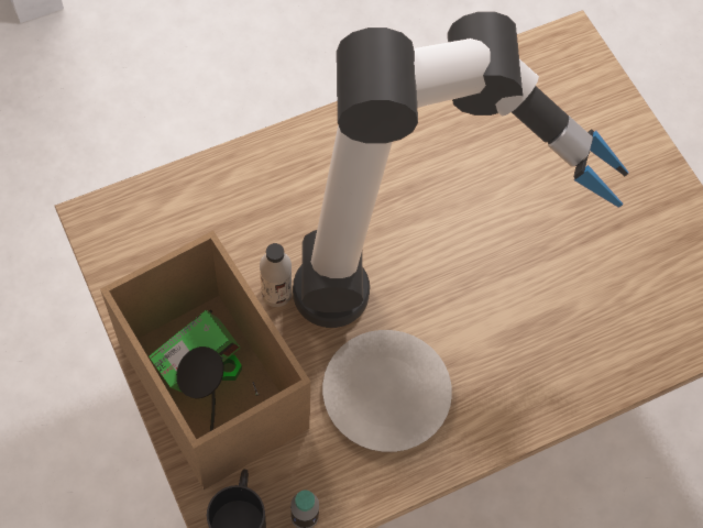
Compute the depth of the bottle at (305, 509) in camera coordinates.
Looks like 1.82 m.
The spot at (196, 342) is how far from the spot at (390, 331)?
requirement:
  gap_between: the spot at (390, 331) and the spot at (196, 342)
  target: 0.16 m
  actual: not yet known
Approximately 0.34 m.
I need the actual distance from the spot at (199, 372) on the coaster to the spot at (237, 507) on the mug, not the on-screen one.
It comes to 0.23 m.
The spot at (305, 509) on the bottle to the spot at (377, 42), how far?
0.74 m or so.
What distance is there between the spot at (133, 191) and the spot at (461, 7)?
Approximately 1.38 m.
